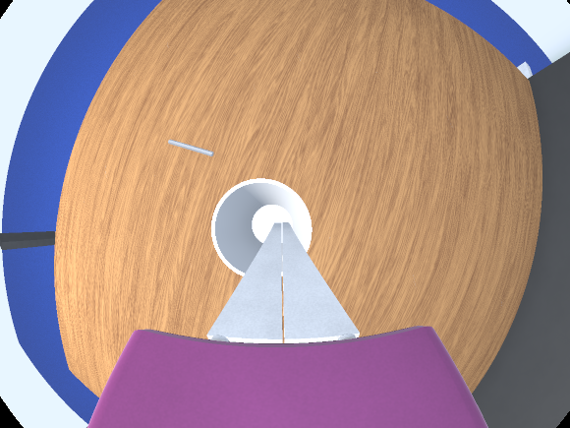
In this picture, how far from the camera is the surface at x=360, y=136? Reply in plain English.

Relative to the camera, the surface at x=360, y=136 sits at a depth of 250 millimeters.

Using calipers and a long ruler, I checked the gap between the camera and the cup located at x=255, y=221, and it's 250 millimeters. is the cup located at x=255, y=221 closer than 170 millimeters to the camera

no

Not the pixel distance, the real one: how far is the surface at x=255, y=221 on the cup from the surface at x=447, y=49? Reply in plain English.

The segment joining the surface at x=255, y=221 on the cup and the surface at x=447, y=49 has a length of 480 millimeters.

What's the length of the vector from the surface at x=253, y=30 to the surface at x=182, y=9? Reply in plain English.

A string stretched from the surface at x=253, y=30 to the surface at x=182, y=9 would measure 207 millimeters.

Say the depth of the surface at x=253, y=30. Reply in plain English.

The surface at x=253, y=30 is at a depth of 257 millimeters.

